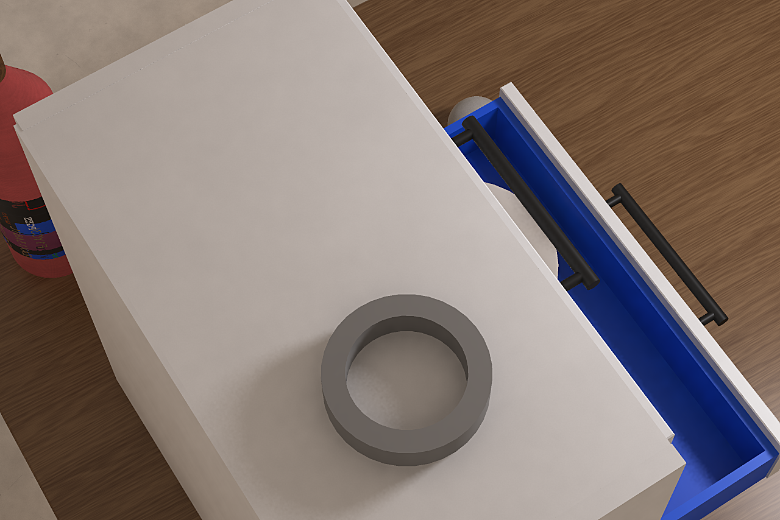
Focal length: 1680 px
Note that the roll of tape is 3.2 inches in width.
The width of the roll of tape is 3.2 inches.
